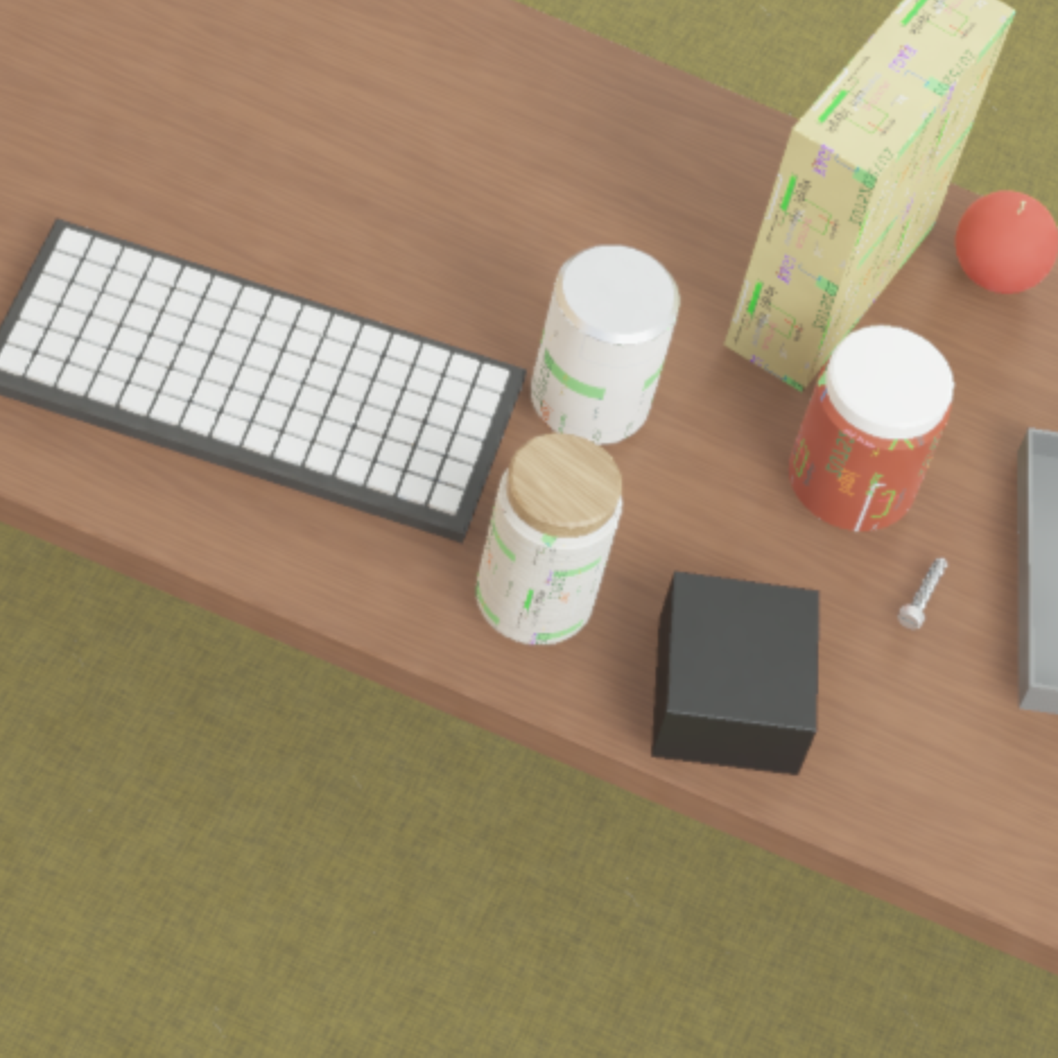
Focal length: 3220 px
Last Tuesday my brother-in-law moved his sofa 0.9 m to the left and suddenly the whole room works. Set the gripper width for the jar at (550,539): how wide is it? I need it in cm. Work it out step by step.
Depth: about 179.7 cm
Endpoints: (491, 521), (606, 555)
Span in pixels = sqrt((606 - 491)^2 + (555 - 521)^2) = 120 px
Actual span = depth * span in pixels / focal length = 179.7 * 120 / 3220 = 6.7 cm
